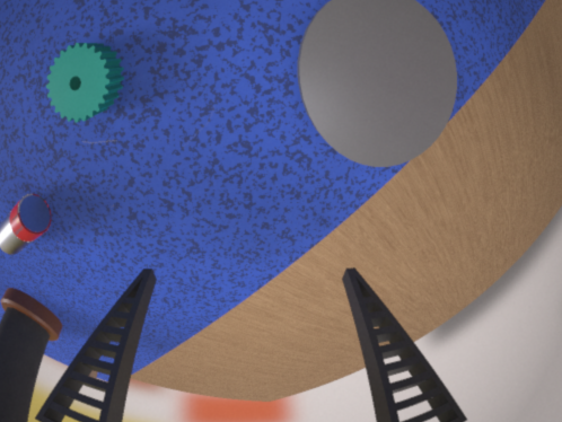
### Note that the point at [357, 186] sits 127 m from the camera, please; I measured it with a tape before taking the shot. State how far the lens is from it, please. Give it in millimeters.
I think there's been a mix-up: it looks like 127 mm, not 127 m.

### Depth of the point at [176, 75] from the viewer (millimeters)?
about 80 mm

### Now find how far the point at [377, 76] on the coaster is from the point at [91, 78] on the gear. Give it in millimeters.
about 118 mm

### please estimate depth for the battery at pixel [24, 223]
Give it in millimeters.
about 75 mm

